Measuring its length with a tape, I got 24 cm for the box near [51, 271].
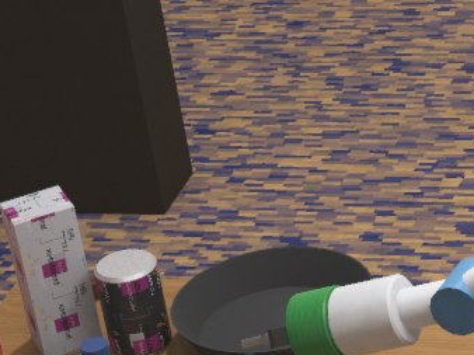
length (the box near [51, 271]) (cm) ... 24
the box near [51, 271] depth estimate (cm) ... 352
